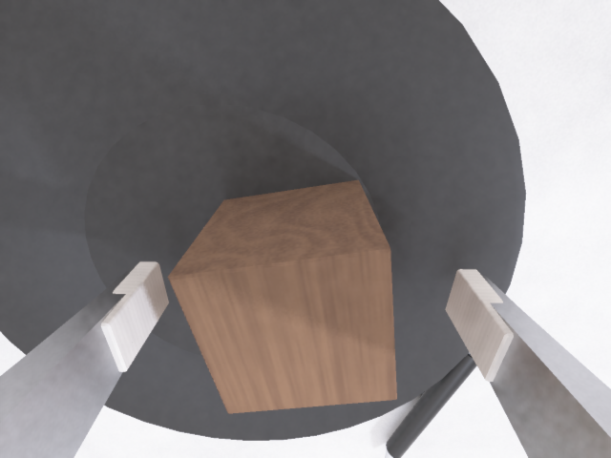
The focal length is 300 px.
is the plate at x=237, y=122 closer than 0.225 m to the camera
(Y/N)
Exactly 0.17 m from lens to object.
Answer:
Y.
